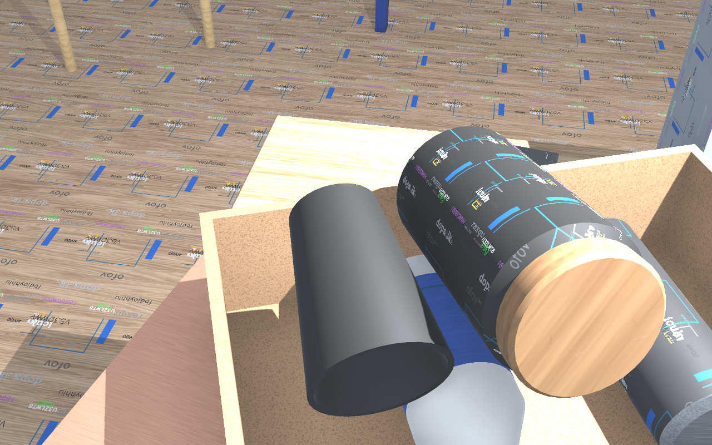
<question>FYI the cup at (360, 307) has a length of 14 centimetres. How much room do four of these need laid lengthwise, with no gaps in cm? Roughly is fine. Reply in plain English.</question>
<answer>That would be 56 centimetres.</answer>
